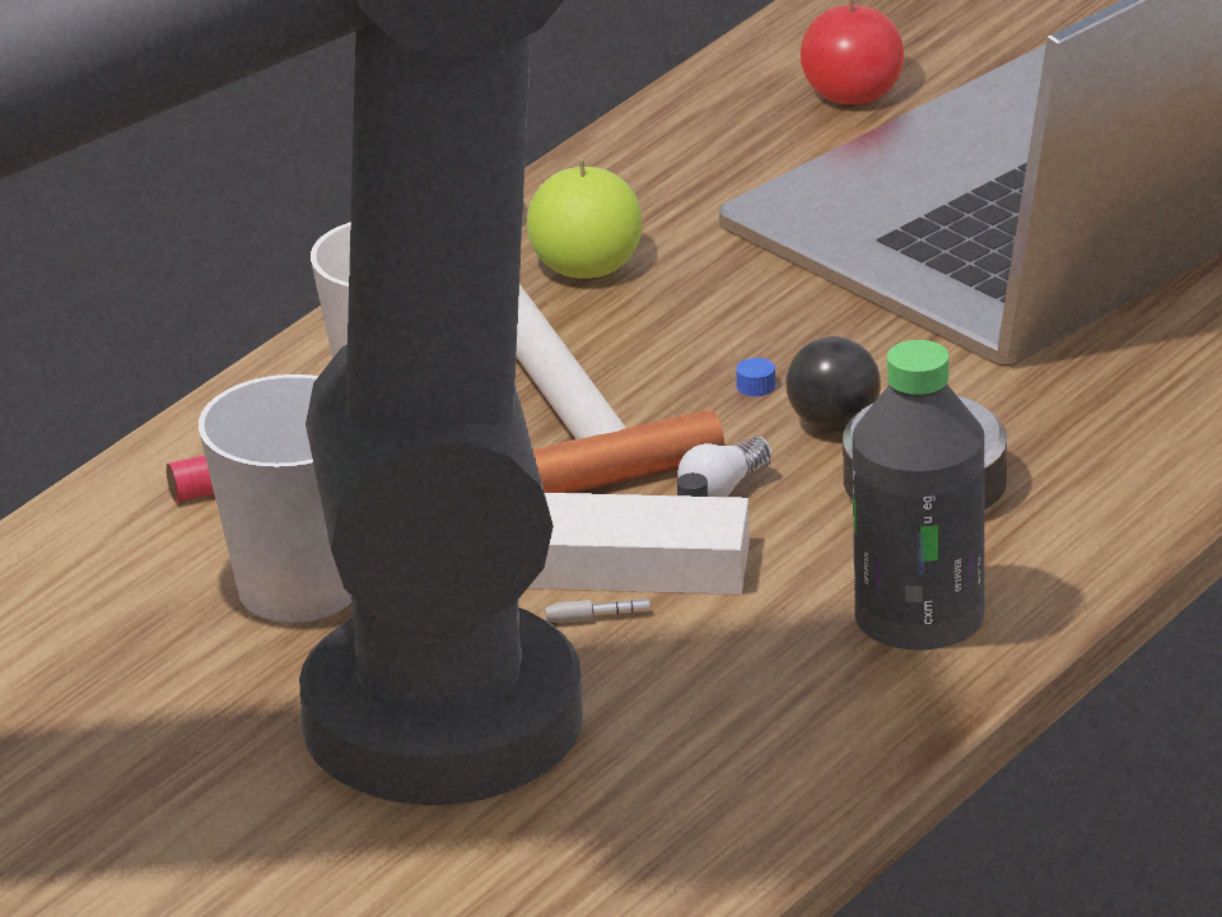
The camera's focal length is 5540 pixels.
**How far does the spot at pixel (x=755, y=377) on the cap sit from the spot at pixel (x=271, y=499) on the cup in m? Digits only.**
0.33

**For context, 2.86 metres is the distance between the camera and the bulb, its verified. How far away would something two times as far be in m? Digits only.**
5.72

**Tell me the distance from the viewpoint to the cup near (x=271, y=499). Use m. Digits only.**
2.74

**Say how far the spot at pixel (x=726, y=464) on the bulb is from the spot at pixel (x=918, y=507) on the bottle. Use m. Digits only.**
0.18

